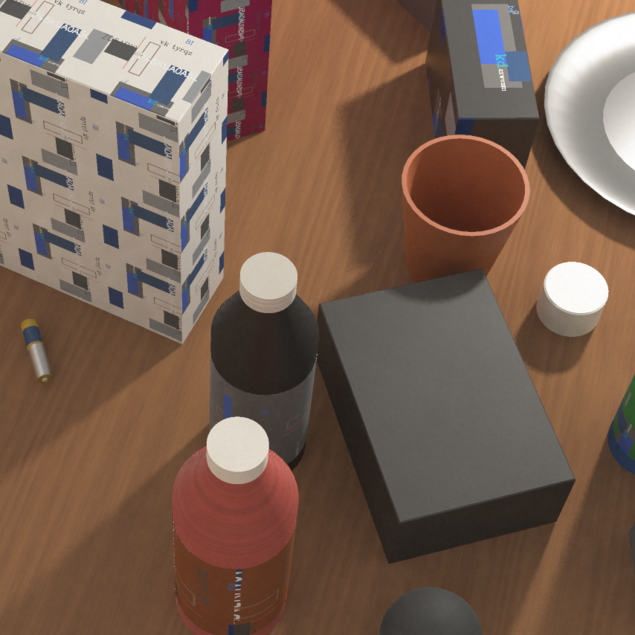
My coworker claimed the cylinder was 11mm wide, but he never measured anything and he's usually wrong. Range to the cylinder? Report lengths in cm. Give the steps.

Actual span ~ 4.0 cm
Opposite edges: (542, 287), (601, 311)
Span in pixels = sqrt((601 - 542)**2 + (311 - 287)**2) = 64 px
Focal length ~ 1490 px
Depth = focal length * actual span / span in pixels = 1490 * 4.0 / 64 = 93.1 cm
